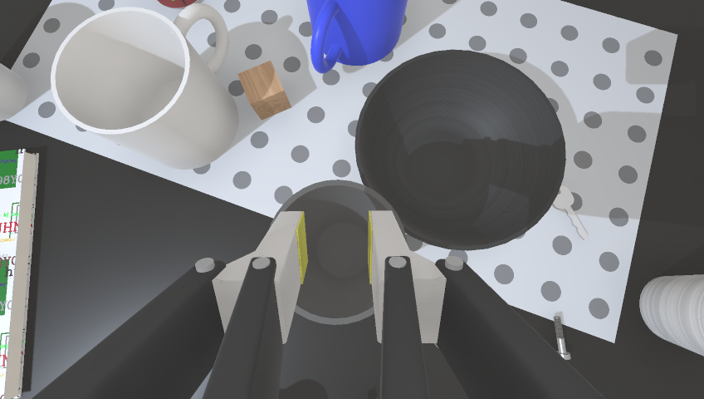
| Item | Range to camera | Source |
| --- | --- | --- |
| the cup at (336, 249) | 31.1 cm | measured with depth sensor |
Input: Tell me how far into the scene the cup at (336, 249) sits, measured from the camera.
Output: That's 31.1 cm.
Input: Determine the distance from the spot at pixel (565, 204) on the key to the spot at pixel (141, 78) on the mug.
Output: It comes to 46.9 cm.
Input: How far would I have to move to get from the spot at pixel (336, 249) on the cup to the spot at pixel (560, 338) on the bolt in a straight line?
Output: 23.4 cm
